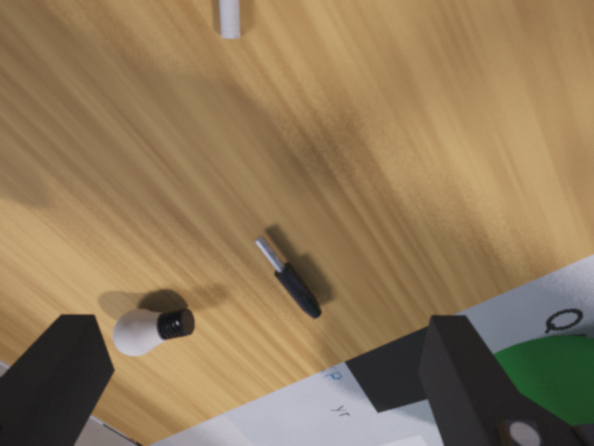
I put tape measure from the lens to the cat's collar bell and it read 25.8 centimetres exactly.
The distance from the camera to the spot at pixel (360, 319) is 16.6 centimetres.
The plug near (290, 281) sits 14.6 centimetres from the camera.
